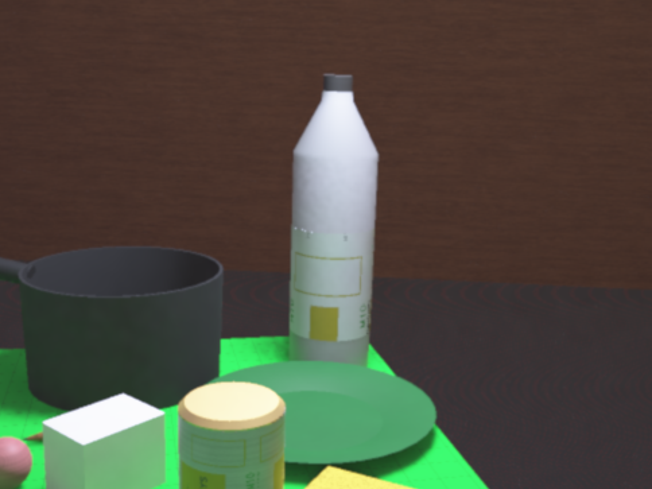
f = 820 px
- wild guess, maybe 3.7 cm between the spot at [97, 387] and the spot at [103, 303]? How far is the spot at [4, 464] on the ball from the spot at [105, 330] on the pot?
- 16.3 cm
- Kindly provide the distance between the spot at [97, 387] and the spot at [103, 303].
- 8.2 cm
